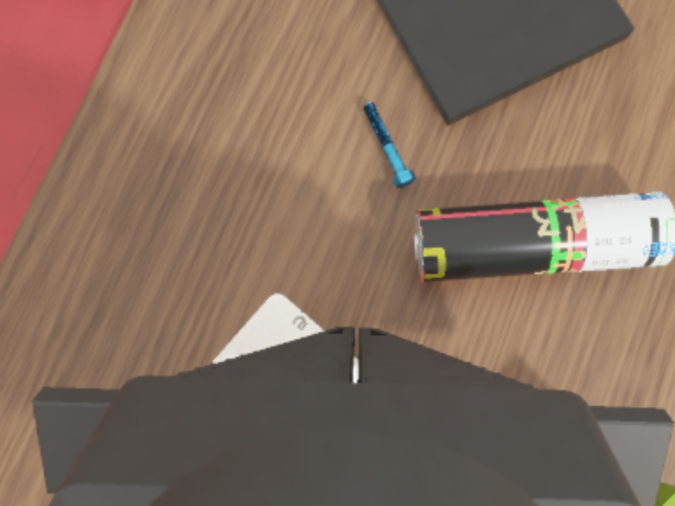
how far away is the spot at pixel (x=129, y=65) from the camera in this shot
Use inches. 8.9 inches
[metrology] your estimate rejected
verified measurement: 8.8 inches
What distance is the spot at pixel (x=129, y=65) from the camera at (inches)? 8.8 inches
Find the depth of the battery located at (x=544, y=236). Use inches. 7.2 inches
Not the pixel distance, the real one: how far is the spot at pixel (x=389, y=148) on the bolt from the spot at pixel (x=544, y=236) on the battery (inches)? 2.1 inches
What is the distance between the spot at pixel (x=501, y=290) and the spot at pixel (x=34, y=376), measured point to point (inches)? 5.5 inches
